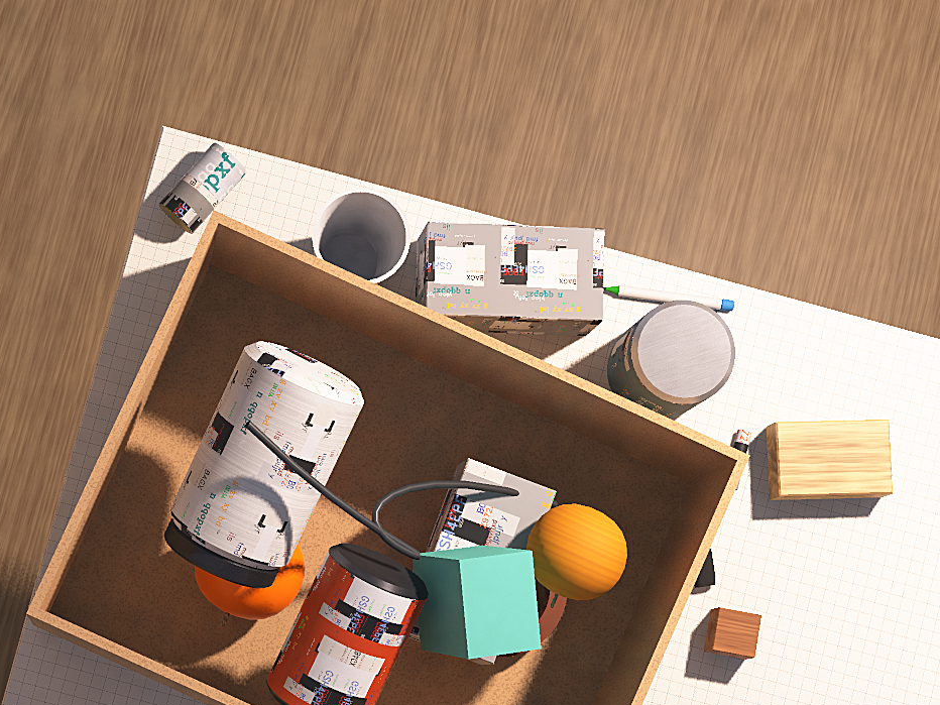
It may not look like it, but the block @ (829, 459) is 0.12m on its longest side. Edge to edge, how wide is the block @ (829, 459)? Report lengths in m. 0.08m
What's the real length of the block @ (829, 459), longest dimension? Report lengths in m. 0.12m
